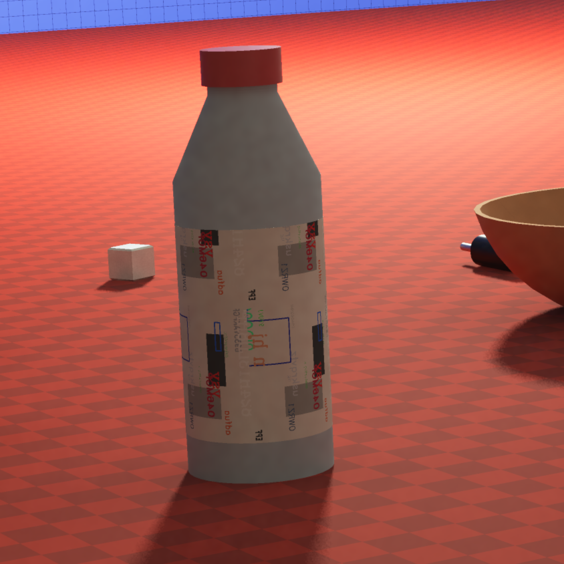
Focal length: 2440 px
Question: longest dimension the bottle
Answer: Roughly 159mm

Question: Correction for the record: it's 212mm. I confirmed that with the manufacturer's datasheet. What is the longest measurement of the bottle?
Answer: 212mm

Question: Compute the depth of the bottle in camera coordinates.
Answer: Roughly 1174mm

